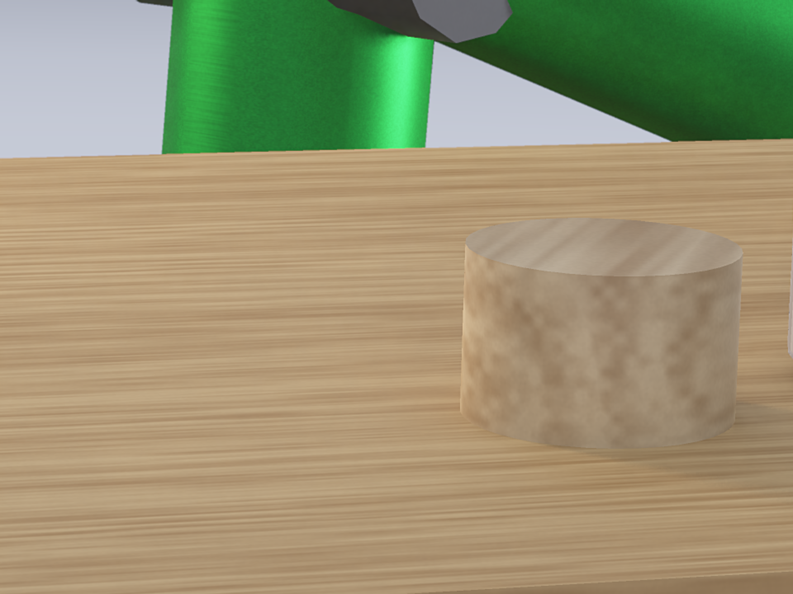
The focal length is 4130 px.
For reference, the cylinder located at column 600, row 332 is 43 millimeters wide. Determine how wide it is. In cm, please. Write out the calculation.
True span: about 4.3 cm (your figure)
There's nothing to calculate: the width is 4.3 cm.
